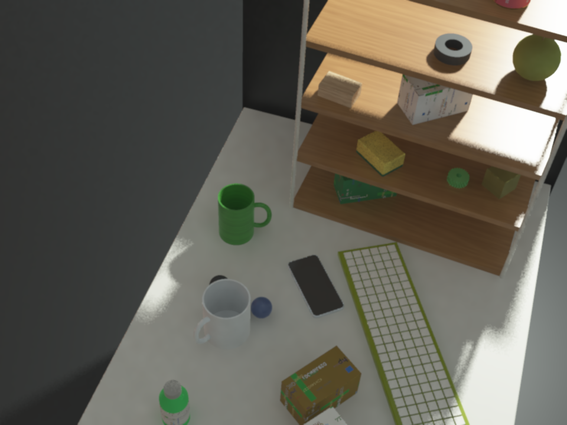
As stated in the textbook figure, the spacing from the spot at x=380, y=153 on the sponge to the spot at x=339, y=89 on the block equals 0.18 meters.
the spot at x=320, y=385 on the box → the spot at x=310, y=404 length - 0.04 meters
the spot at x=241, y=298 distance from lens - 1.66 meters
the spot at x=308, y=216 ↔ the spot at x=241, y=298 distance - 0.31 meters
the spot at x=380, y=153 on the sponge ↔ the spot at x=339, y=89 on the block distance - 0.18 meters
